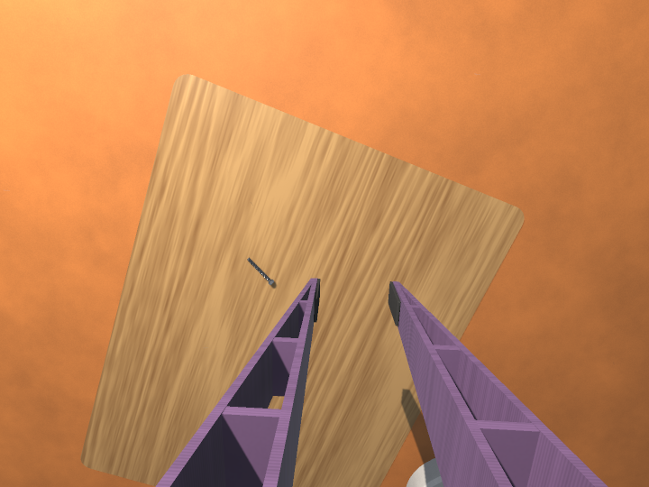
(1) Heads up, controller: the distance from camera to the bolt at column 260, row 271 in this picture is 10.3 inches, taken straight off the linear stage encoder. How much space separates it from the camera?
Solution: 10.3 inches
